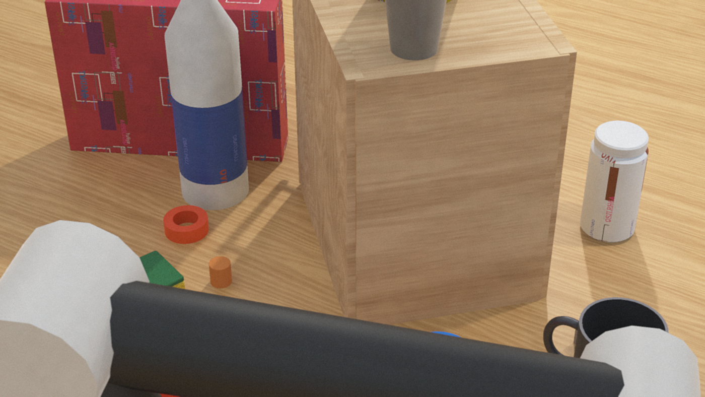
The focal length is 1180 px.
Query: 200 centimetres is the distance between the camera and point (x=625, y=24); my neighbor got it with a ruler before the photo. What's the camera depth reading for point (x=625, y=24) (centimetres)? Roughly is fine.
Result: 200
